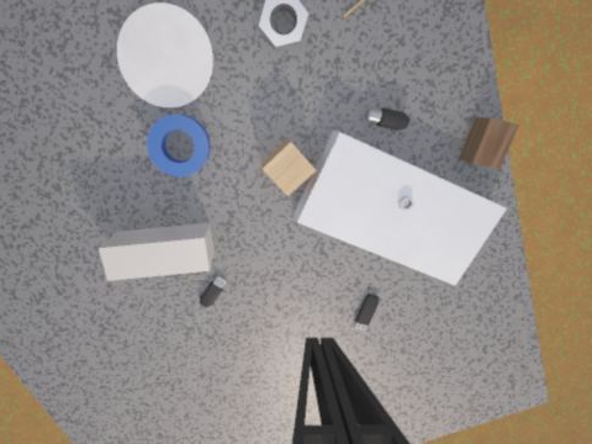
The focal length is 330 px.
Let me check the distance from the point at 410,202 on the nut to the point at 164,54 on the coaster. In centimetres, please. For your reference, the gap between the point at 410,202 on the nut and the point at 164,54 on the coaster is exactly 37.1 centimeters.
37.1 centimeters.
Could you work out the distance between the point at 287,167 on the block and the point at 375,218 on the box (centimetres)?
Approximately 14.5 centimeters.
